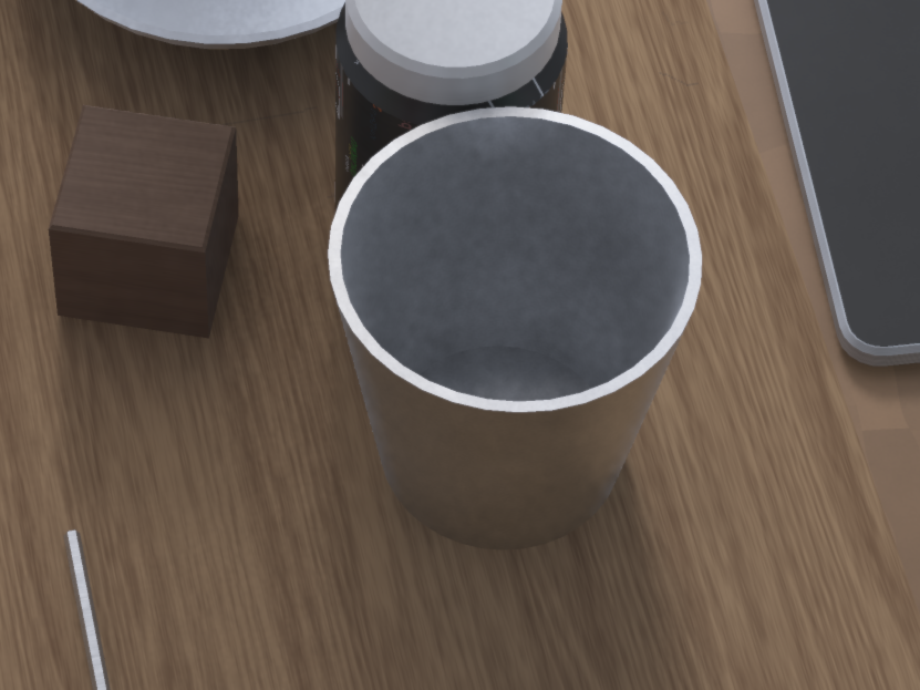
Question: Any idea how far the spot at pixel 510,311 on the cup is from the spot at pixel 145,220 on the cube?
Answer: They're about 101 millimeters apart.

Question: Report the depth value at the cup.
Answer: It's about 955 millimeters away.

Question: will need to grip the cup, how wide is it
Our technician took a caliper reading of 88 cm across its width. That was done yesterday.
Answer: That 88 cm doesn't fit this picture. I'd estimate 88 millimeters.

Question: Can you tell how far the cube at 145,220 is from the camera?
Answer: The cube at 145,220 sits about 941 millimeters away.

